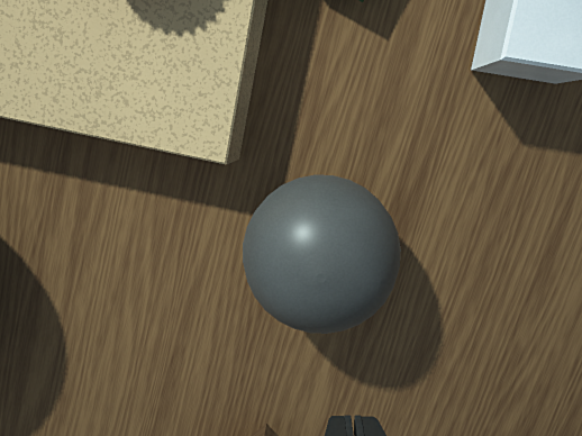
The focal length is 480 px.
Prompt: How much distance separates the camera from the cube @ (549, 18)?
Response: roughly 17.5 centimeters

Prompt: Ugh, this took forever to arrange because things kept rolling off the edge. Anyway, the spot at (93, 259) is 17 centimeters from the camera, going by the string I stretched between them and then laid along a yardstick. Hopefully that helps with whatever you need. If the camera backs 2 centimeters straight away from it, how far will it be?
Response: 19 centimeters

